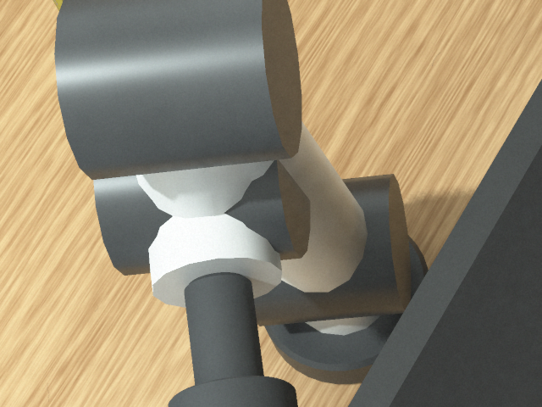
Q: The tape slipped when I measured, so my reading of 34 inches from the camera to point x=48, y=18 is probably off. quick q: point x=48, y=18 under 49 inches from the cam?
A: No.
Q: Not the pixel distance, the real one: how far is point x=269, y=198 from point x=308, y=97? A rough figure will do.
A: 21 inches.
